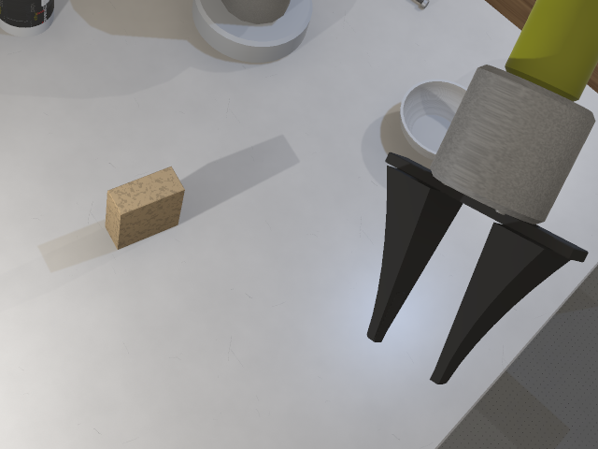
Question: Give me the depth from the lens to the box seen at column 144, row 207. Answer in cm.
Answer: 88.2 cm.

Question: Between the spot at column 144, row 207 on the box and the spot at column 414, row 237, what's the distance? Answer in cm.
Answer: 41.8 cm.

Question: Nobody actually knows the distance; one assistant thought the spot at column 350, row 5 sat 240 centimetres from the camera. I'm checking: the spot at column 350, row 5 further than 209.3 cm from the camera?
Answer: Nope.

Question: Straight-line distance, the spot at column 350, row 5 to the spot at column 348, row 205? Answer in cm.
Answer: 26.2 cm.

